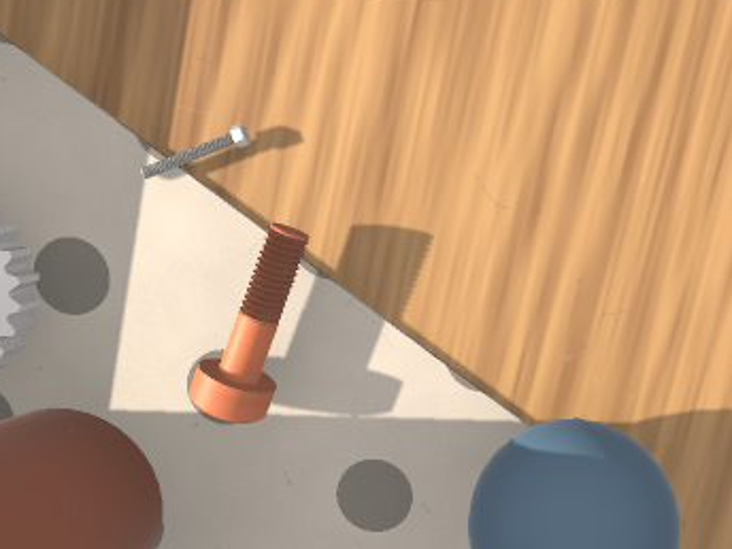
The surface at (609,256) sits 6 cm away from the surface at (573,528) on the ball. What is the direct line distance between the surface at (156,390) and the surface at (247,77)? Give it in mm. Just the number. 70
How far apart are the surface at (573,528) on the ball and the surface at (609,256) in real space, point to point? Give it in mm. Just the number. 60
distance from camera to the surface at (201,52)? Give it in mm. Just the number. 186
